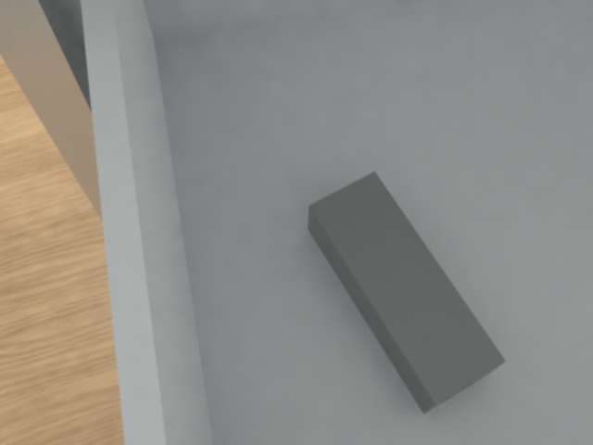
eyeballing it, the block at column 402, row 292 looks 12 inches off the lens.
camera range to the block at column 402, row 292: 9.7 inches.
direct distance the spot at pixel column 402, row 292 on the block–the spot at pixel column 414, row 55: 4.7 inches.
